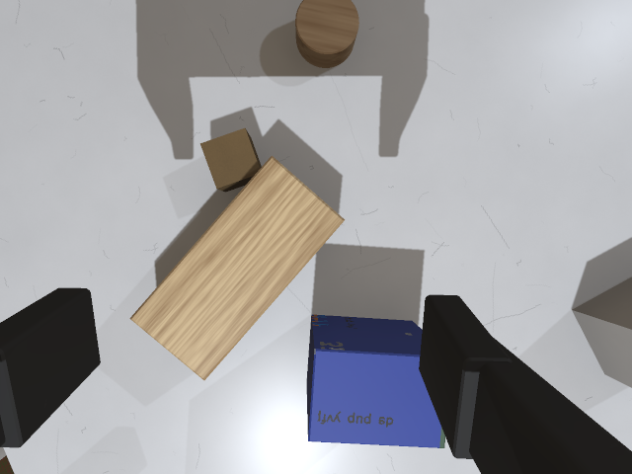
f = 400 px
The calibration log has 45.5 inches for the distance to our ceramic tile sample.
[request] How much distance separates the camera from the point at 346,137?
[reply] About 9.9 inches.
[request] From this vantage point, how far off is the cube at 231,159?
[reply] Looks like 8.8 inches.
